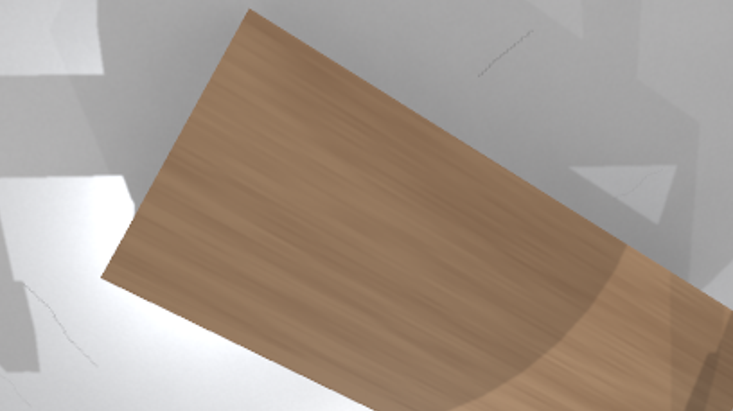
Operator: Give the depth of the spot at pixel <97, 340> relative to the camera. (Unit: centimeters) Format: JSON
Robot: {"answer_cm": 9.8}
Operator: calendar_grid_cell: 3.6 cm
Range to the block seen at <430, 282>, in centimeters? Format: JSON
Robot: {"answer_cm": 8.3}
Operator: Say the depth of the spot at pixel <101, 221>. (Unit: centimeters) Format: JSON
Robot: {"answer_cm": 9.1}
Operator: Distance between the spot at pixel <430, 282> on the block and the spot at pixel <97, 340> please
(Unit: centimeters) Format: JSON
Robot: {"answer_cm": 6.2}
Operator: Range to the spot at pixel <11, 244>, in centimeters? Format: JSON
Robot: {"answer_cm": 8.9}
